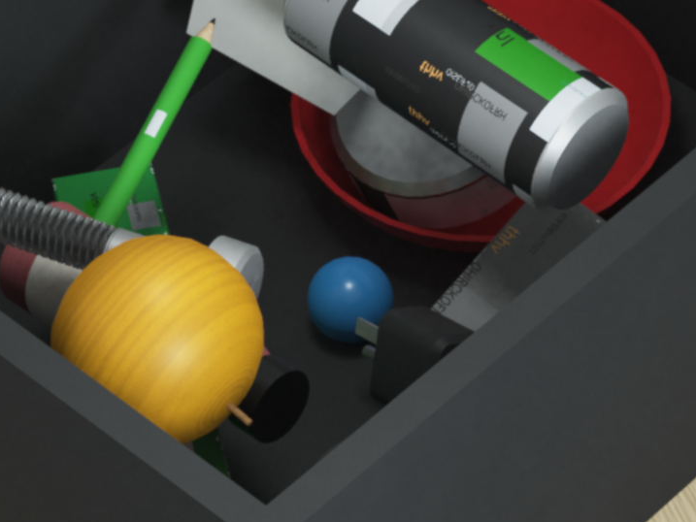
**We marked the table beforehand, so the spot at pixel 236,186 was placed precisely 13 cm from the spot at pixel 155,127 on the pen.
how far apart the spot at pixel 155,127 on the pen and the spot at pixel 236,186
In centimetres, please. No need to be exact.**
That's given as 13 cm.

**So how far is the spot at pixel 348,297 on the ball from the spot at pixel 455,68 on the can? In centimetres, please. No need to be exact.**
It comes to 12 cm.

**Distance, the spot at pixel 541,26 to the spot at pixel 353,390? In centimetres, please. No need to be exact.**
I get 19 cm.

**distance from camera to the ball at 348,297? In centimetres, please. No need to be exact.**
150 cm from the camera.

